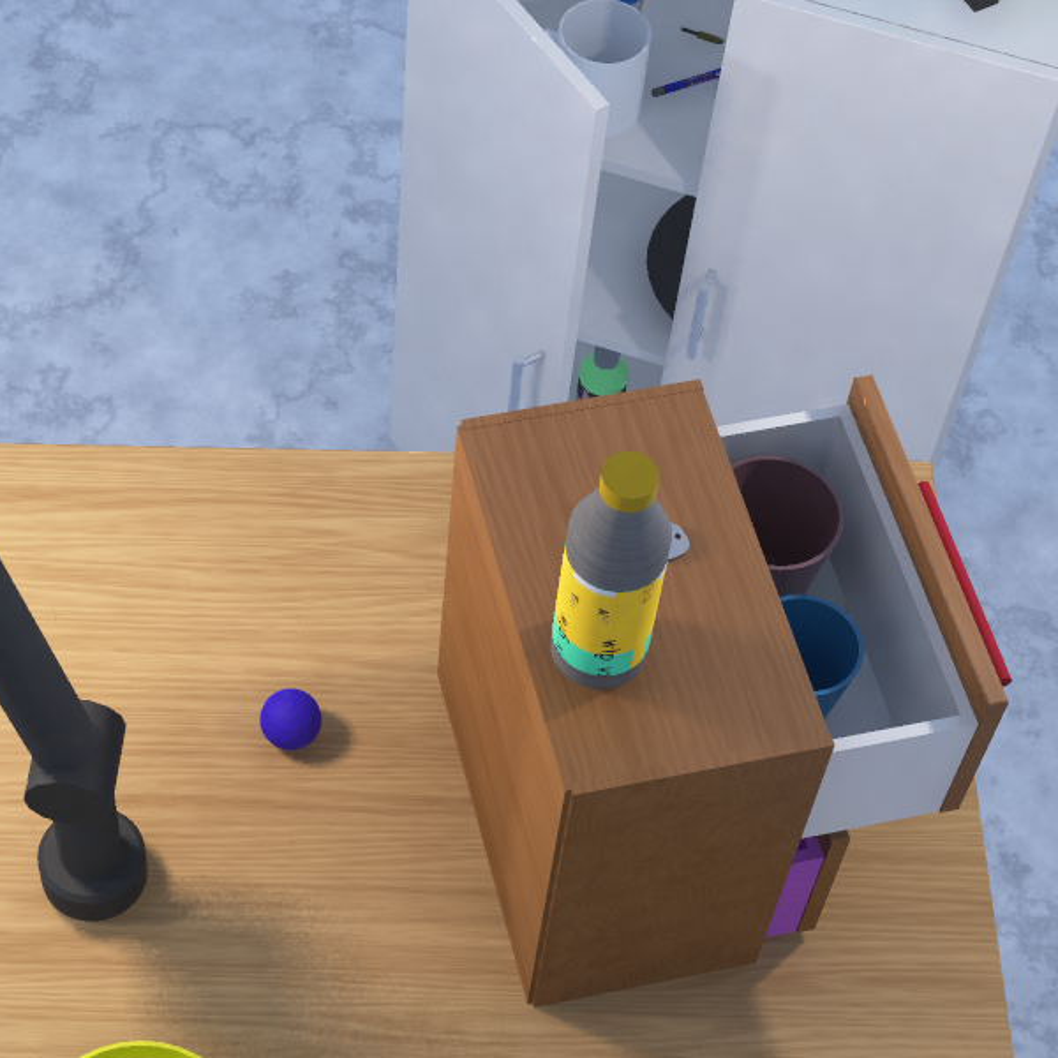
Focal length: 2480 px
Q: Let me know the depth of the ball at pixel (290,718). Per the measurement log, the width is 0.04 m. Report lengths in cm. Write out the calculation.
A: Physical size = 4.0 cm (given)
Edge pixels: (268, 697), (311, 739)
Apparent size = sqrt((311 - 268)**2 + (739 - 697)**2) = 60 px
Depth = focal length * physical size / apparent size = 2480 * 4.0 / 60 = 165.3 cm
